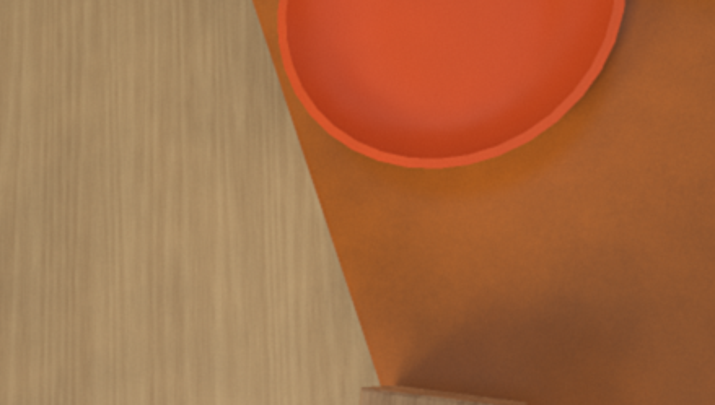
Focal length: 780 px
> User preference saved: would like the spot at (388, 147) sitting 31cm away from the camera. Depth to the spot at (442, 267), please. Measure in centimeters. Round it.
Roughly 26cm
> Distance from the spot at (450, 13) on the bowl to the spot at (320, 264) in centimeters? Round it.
Roughly 9cm
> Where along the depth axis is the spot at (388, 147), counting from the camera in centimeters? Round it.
Roughly 25cm
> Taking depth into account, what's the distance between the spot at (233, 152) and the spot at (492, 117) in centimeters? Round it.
Roughly 9cm
